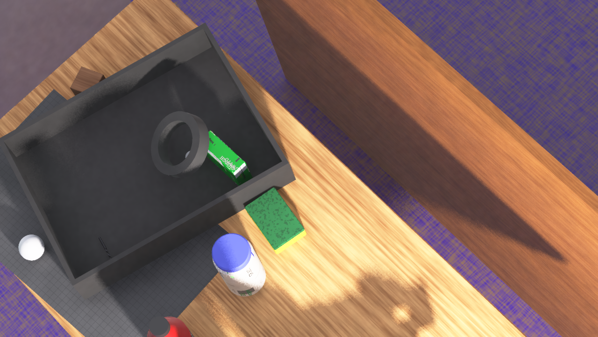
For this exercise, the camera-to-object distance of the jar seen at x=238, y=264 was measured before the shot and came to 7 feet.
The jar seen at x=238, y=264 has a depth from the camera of 7 feet.
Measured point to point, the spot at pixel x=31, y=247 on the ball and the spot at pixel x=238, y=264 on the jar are 1 foot apart.
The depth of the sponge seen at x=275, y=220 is 7 feet.
